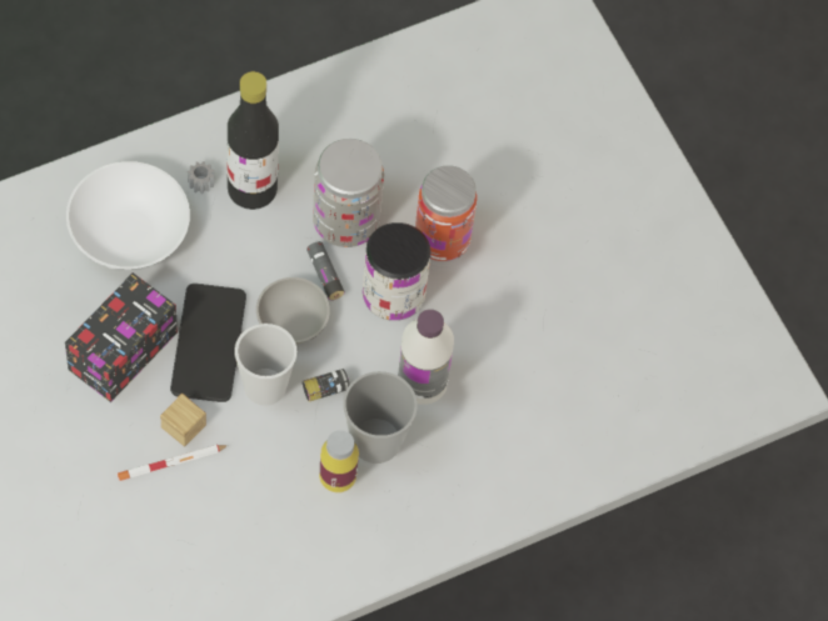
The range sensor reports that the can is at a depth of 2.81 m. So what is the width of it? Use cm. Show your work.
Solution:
Distance from the camera = 281.0 cm (your figure)
Edges: (364, 268), (427, 274)
Size in pixels = √((427 - 364)² + (274 - 268)²) = 63 px
Focal length ≈ 2780 px
Physical size = distance from the camera · size in pixels / focal length = 281.0 · 63 / 2780 = 6.4 cm
